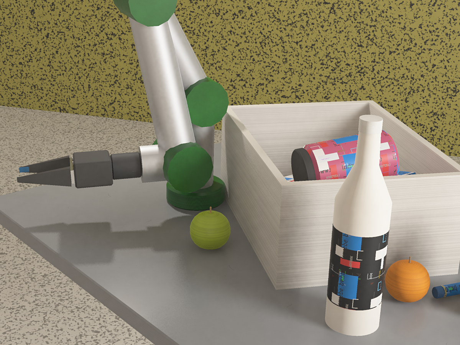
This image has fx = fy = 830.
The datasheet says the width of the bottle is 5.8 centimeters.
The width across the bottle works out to 5.8 centimeters.
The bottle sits 84.8 centimeters from the camera.
